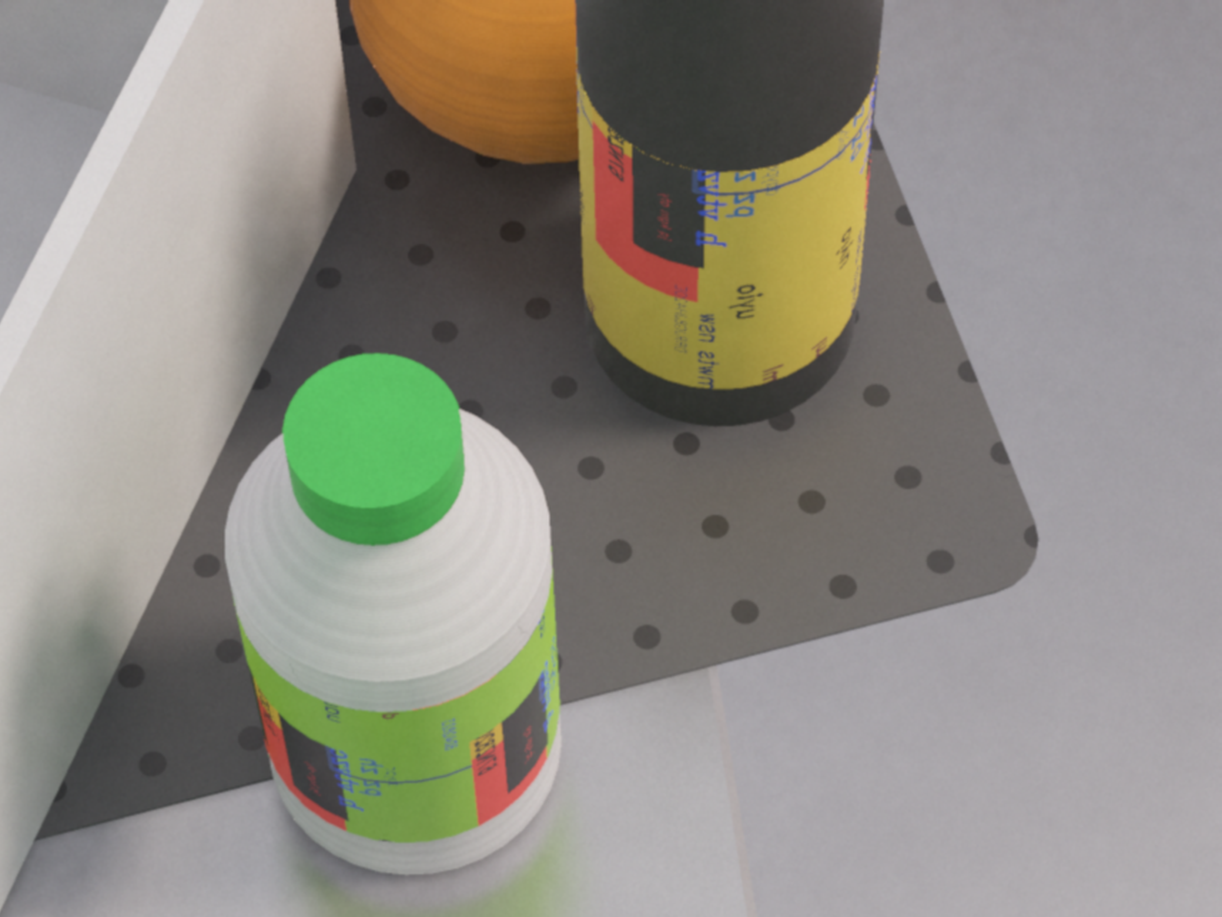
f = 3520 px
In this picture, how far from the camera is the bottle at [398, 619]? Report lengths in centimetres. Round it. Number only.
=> 60
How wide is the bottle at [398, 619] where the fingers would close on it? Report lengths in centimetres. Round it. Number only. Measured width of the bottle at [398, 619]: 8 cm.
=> 8
